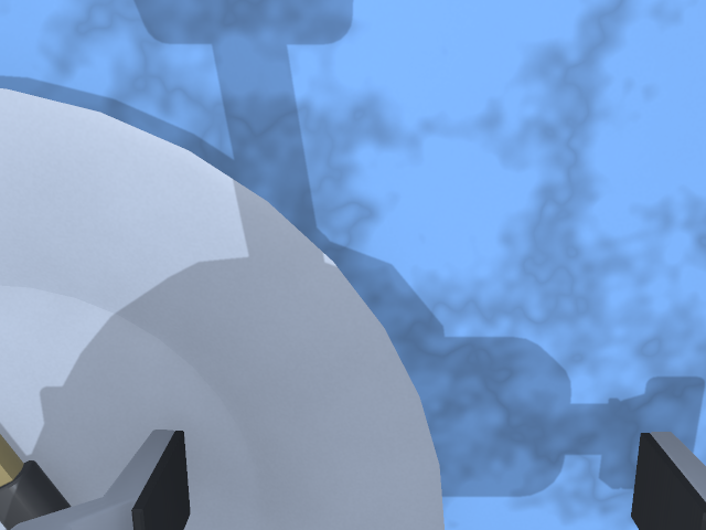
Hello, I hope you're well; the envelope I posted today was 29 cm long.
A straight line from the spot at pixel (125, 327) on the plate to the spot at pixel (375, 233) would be 6 cm long.
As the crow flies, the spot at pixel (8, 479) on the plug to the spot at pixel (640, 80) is 16.2 cm.
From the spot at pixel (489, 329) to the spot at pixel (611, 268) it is 3 cm.
